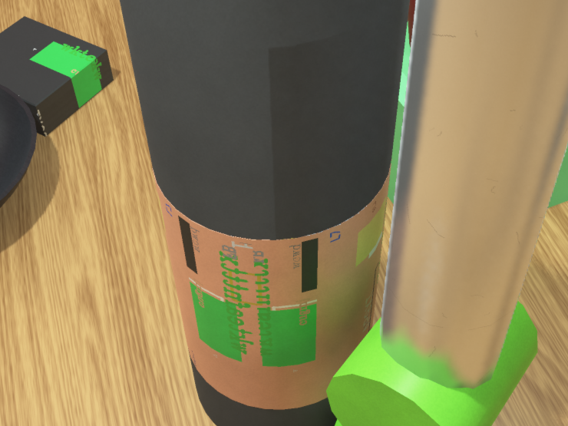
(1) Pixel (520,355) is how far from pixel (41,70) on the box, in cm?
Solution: 38.1 centimetres
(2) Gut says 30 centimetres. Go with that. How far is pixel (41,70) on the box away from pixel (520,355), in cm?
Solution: 38.1 centimetres
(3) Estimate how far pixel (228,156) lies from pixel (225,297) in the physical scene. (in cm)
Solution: 7.4 centimetres
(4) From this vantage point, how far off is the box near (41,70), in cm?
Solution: 54.1 centimetres
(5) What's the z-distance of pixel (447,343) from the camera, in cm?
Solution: 25 centimetres
